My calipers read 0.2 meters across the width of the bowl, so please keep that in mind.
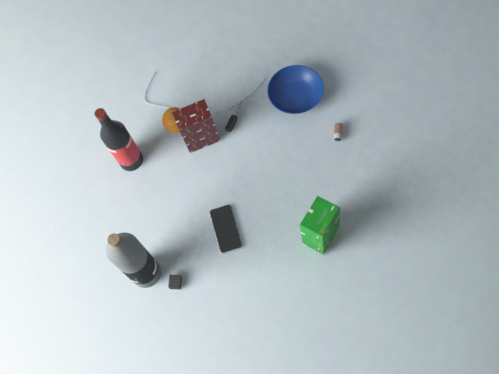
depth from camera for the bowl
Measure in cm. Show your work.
True span ≈ 20.0 cm (from the question)
Edge pixels: (267, 89), (323, 89)
Span in the image = 323 − 267 = 56 px
Focal length ≈ 680 px
Distance = focal length × true span / span in the image = 680 × 20.0 / 56 = 242.9 cm
